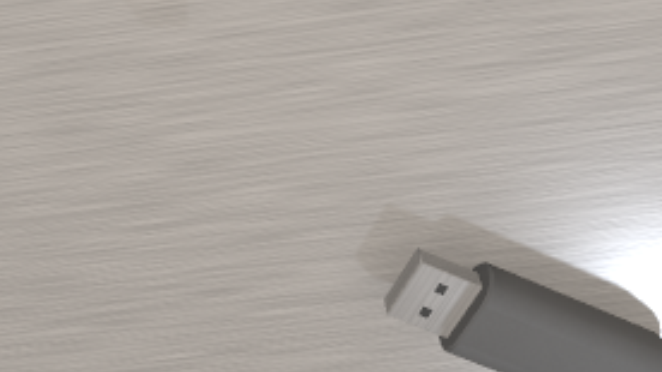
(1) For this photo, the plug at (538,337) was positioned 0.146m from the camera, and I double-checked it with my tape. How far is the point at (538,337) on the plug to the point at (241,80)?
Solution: 0.057m
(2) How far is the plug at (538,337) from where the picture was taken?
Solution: 0.146m
